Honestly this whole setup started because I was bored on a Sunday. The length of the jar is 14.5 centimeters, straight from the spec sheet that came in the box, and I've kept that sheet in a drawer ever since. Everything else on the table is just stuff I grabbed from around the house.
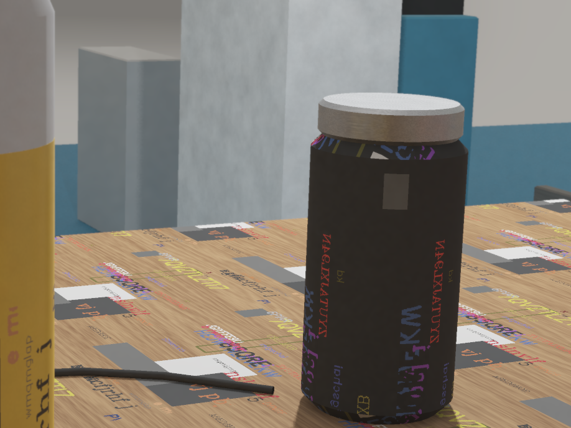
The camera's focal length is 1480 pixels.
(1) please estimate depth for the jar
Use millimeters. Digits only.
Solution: 622
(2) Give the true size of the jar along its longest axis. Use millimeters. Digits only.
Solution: 145
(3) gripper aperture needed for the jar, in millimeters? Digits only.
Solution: 67
